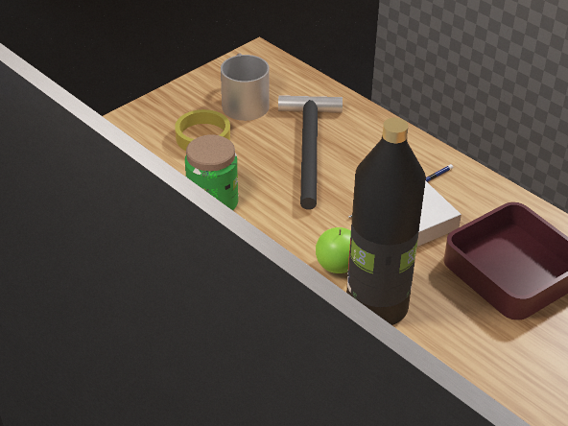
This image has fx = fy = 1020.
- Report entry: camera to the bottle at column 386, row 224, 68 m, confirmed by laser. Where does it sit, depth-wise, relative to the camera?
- 68 m can't be right. It looks like about 1.27 m.
